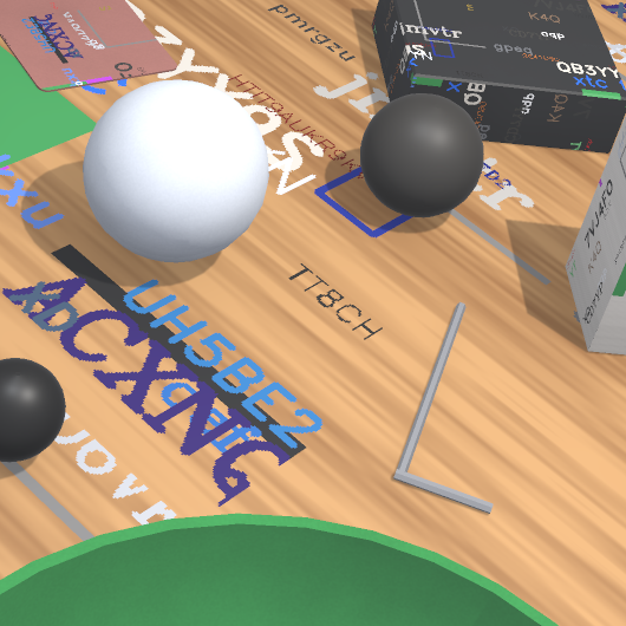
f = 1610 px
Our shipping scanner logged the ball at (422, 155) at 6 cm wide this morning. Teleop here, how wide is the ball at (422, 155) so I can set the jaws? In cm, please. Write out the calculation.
True size = 6.0 cm (from the question)
Answer: 6.0 cm
